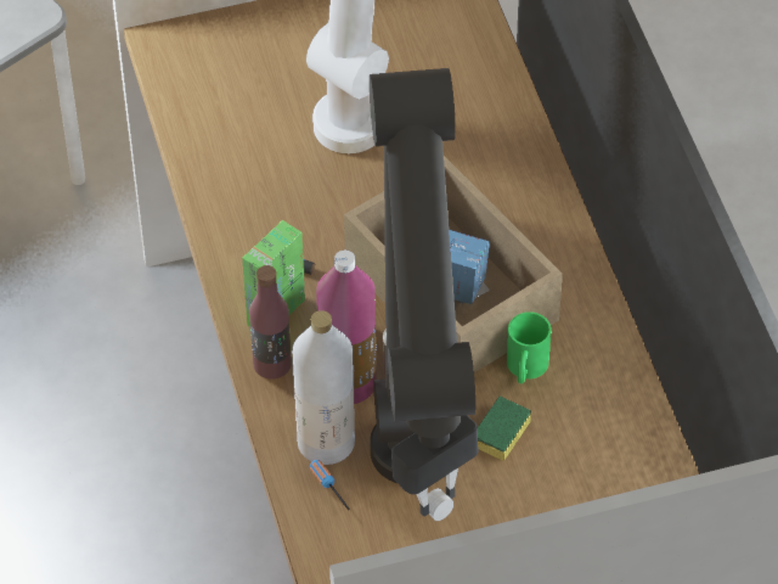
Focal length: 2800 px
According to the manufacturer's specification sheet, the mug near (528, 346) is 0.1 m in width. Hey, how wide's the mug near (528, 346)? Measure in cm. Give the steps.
True size ~ 10.0 cm (your figure)
No estimate is needed, so the answer is 10.0 cm.
